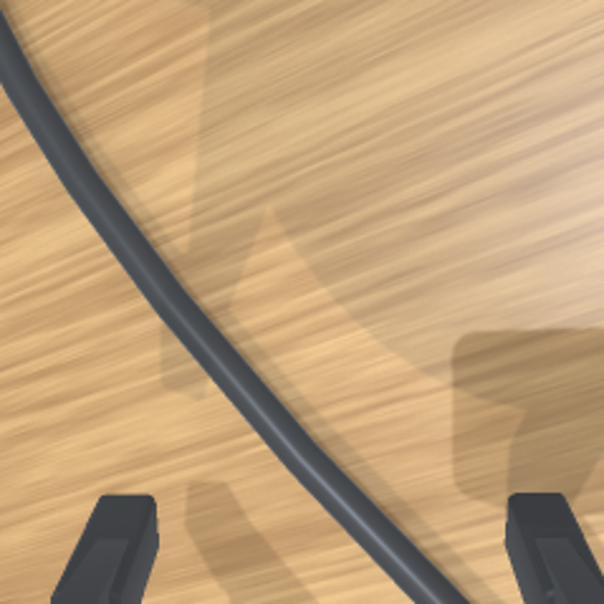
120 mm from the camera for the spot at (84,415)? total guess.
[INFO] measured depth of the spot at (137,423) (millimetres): 163
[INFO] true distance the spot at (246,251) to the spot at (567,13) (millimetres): 65
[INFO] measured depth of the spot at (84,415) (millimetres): 167
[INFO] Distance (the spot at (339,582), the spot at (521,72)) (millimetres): 89
